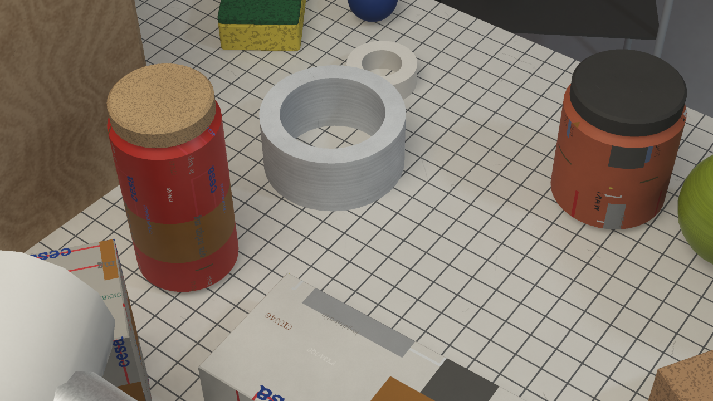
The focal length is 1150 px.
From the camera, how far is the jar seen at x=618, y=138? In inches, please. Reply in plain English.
That's 29.4 inches.
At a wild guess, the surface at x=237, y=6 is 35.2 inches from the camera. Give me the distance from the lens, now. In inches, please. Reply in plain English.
I'd say 37 inches.
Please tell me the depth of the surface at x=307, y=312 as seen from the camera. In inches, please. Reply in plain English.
Its depth is about 28.1 inches.
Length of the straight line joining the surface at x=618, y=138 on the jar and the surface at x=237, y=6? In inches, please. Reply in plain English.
It's about 13.8 inches.
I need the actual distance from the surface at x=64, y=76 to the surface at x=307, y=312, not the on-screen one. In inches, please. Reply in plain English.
They're about 8.7 inches apart.
